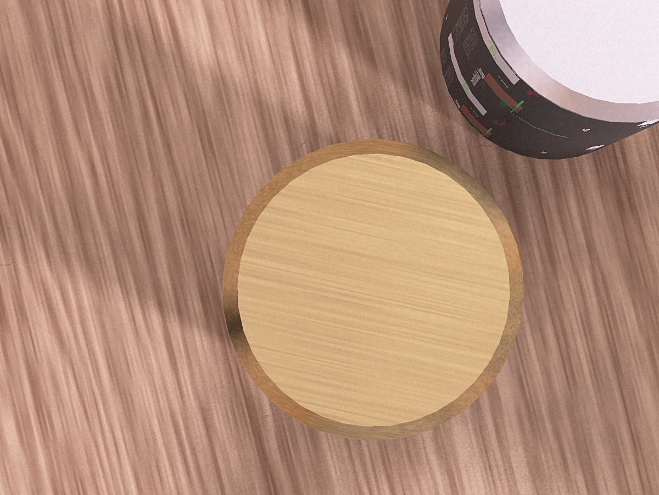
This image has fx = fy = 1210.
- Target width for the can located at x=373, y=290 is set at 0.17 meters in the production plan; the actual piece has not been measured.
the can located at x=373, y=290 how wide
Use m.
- Maybe 0.073 meters.
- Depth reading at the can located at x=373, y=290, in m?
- Roughly 0.292 meters.
